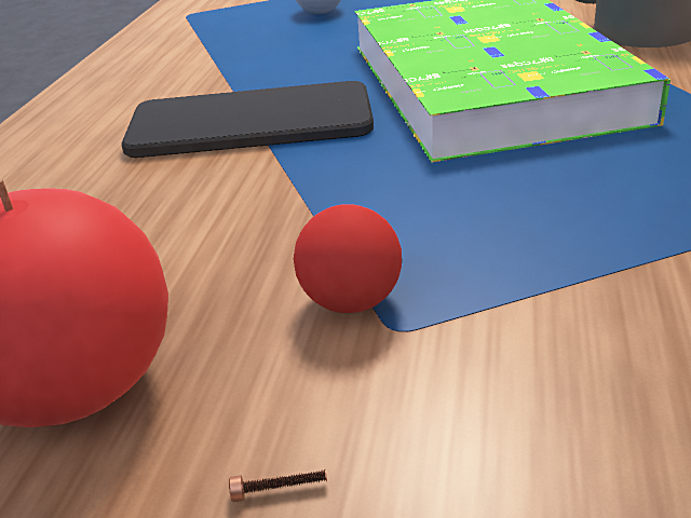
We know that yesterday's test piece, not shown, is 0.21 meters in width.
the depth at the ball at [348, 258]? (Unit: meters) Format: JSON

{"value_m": 0.286}

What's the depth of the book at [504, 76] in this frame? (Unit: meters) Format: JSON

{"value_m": 0.437}

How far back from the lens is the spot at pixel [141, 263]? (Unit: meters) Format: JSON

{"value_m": 0.256}

